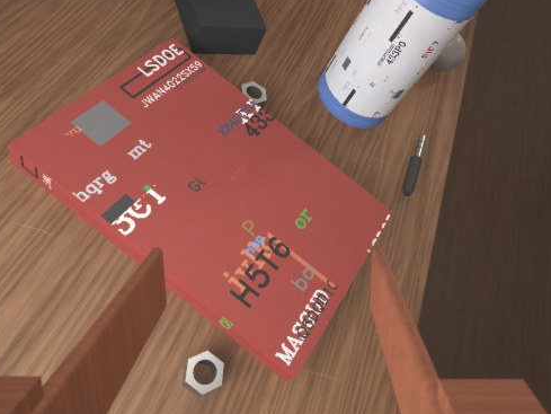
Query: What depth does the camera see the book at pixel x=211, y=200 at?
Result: 29.8 cm
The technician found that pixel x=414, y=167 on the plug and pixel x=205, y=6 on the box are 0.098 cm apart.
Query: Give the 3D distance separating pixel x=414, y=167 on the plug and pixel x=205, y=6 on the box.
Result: Roughly 20.6 cm. The 0.098 cm figure must have the wrong number or unit.
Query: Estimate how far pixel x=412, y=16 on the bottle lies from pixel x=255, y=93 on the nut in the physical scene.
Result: 12.9 cm
